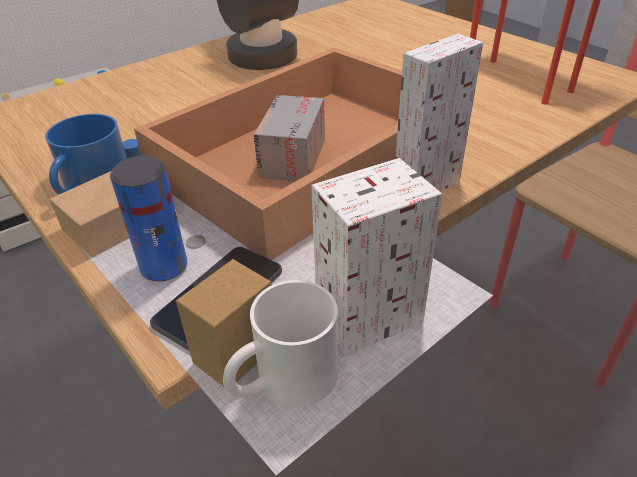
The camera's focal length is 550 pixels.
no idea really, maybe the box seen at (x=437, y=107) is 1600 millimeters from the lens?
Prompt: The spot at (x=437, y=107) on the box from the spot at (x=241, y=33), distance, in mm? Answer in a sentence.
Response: The 3D distance between the spot at (x=437, y=107) on the box and the spot at (x=241, y=33) comes to 527 millimeters.

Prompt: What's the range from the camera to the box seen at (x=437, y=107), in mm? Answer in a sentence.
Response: Measured from the camera, the box seen at (x=437, y=107) is 630 millimeters away.

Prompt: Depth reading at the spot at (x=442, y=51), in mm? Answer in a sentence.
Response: The spot at (x=442, y=51) is at a depth of 604 millimeters.

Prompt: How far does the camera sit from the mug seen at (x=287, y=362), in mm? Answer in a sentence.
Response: The z-distance from the camera to the mug seen at (x=287, y=362) is 443 millimeters.

